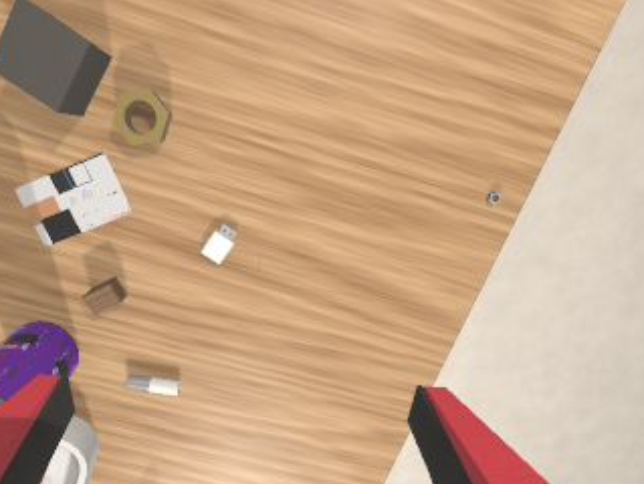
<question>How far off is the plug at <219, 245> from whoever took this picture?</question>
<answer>The plug at <219, 245> sits 36.7 cm from the camera.</answer>
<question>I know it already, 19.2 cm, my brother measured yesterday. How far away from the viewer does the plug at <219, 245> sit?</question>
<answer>In camera coordinates, the plug at <219, 245> has a depth of 19.2 cm.</answer>
